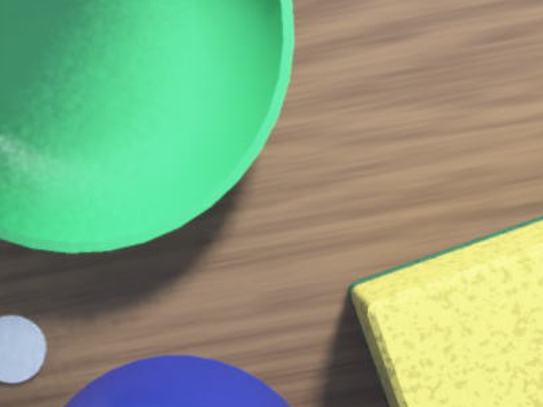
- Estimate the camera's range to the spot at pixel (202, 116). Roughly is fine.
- 0.23 m.
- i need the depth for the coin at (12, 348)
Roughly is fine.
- 0.24 m.
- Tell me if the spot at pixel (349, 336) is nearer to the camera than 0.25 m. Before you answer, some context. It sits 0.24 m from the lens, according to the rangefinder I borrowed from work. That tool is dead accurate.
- Yep.
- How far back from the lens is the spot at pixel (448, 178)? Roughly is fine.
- 0.24 m.
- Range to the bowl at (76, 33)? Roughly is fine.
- 0.22 m.
